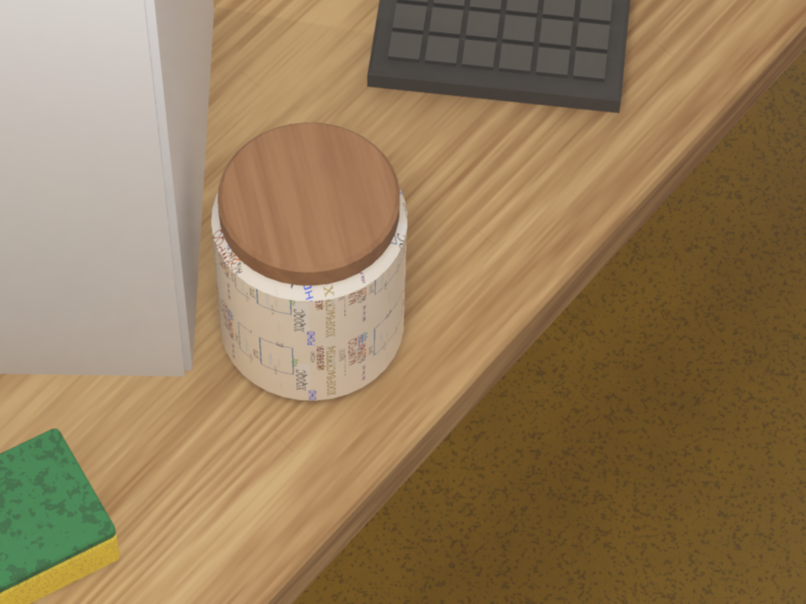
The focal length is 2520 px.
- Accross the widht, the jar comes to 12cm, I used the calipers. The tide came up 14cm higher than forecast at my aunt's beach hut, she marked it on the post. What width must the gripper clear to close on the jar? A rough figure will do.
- 12cm.
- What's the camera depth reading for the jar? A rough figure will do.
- 154cm.
